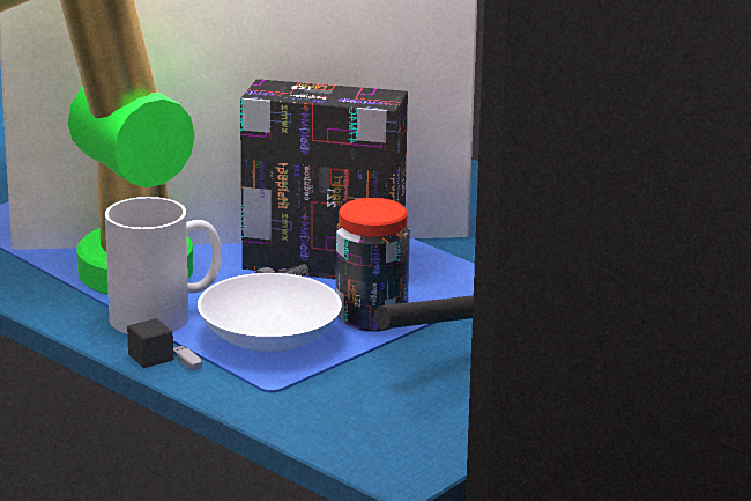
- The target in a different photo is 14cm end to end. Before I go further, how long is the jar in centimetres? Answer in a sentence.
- The longest visible dimension of the jar is 13cm.
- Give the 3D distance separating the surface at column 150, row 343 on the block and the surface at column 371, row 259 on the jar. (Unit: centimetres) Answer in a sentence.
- Taking depth into account, the surface at column 150, row 343 on the block and the surface at column 371, row 259 on the jar are 23cm apart.
